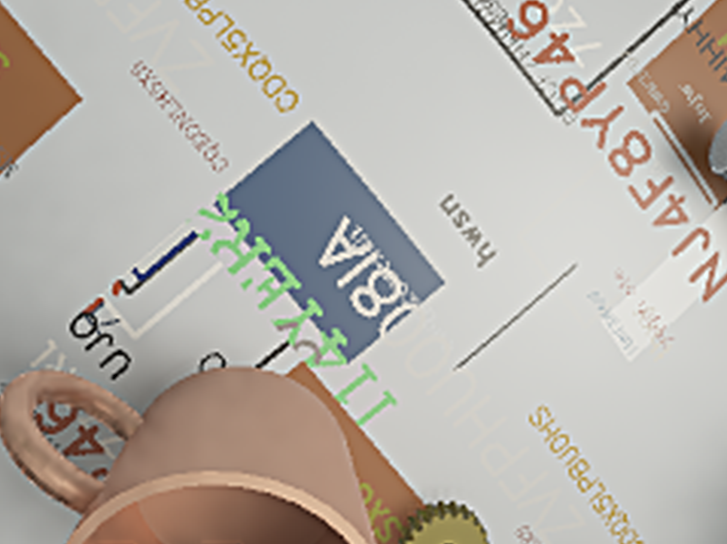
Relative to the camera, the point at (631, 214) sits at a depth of 27.3 centimeters.
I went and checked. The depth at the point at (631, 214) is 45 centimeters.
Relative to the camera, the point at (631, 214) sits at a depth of 45 centimeters.
